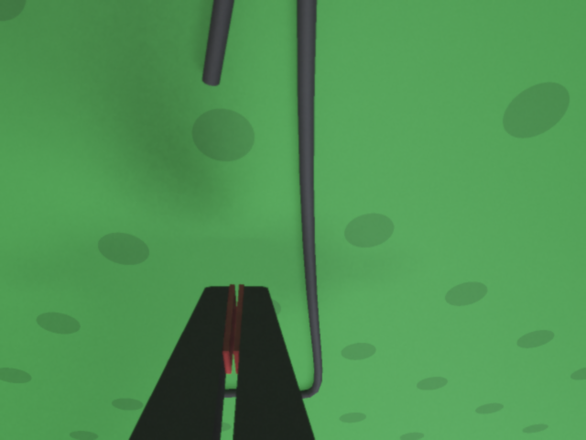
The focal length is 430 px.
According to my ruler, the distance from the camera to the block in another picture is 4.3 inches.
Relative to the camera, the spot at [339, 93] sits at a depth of 4 inches.
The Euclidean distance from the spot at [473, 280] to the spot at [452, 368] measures 2.8 inches.
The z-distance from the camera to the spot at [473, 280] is 6.2 inches.
